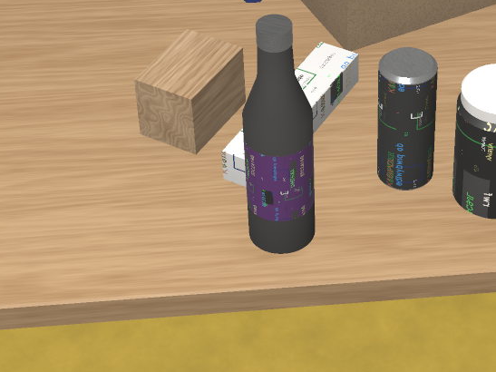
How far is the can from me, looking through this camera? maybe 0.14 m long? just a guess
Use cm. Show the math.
True span: about 13.9 cm
Edges: (406, 190), (408, 47)
Span in the image = sqrt((408 - 406)^2 + (190 - 47)^2) = 143 px
Focal length: about 1570 px
Distance = focal length * true span / span in the image = 1570 * 13.9 / 143 = 152.6 cm
